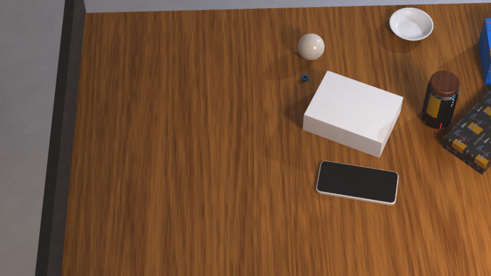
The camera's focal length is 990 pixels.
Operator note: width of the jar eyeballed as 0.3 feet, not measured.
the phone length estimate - 0.5 feet.
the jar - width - 0.2 feet.
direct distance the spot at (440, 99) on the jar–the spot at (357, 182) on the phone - 0.7 feet.
